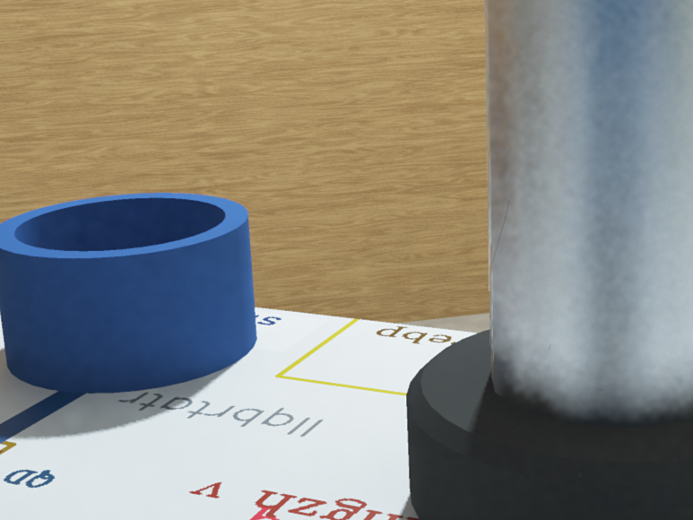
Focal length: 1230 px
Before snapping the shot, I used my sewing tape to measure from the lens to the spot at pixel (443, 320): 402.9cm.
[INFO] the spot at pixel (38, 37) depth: 357.4cm
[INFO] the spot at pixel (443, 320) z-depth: 402.9cm
